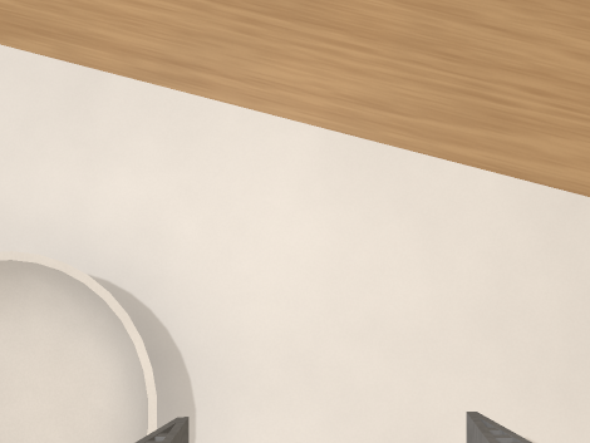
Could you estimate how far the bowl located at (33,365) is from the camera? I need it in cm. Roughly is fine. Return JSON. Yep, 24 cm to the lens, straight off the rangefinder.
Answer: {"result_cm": 24}
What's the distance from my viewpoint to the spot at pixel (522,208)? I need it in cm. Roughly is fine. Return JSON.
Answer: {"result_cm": 23}
